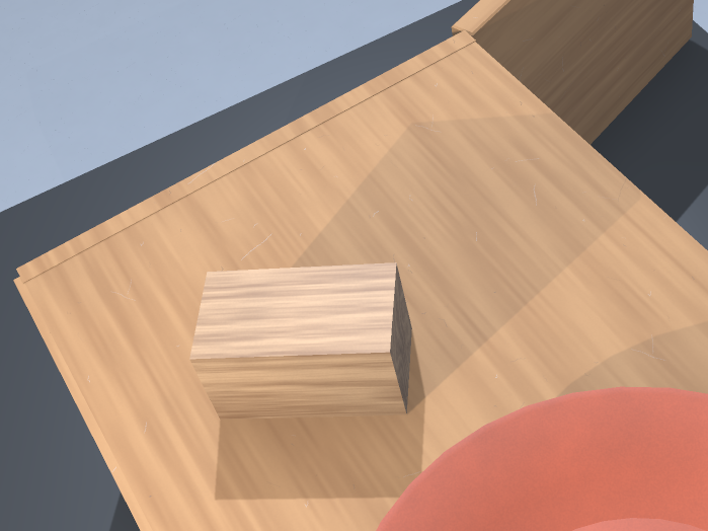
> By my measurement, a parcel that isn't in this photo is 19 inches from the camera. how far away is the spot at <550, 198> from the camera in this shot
Around 20.5 inches.
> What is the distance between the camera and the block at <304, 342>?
Approximately 17.3 inches.
